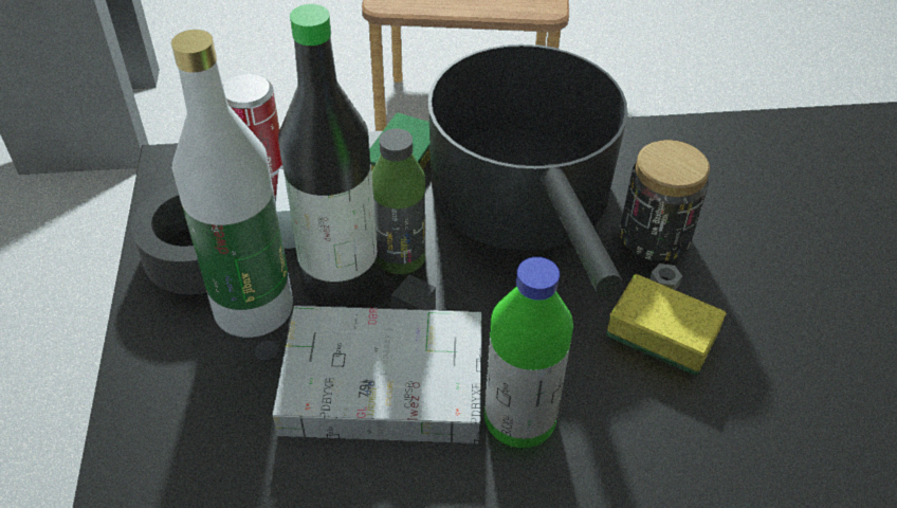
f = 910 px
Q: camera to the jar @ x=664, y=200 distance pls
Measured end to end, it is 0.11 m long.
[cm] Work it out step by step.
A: Actual span: about 11.0 cm, as given
Endpoints: (649, 259), (679, 142)
Apparent span = sqrt((679 - 649)^2 + (259 - 142)^2) = 121 px
Distance from the camera = focal length * actual span / apparent span = 910 * 11.0 / 121 = 82.7 cm
